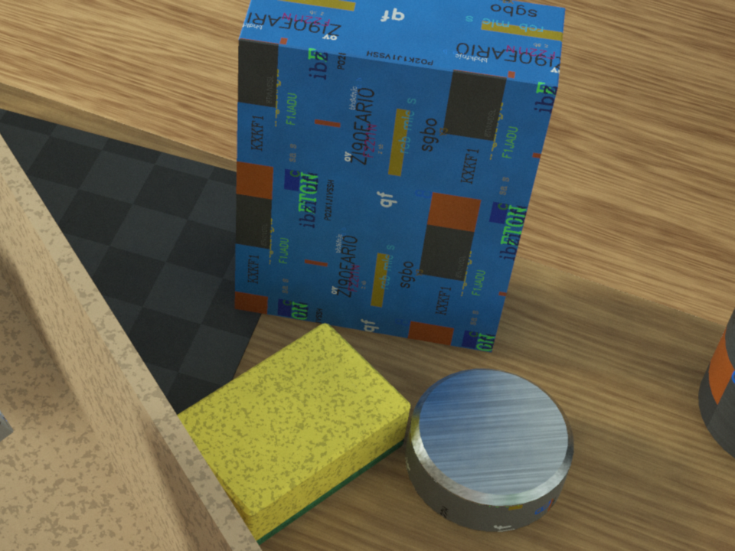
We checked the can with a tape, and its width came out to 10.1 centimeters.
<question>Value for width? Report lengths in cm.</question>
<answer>10.1 centimeters</answer>
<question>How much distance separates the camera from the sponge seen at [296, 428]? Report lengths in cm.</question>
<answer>The camera is 88.7 centimeters from the sponge seen at [296, 428].</answer>
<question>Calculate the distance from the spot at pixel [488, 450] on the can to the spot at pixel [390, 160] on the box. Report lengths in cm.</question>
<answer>Straight line: 19.3 centimeters.</answer>
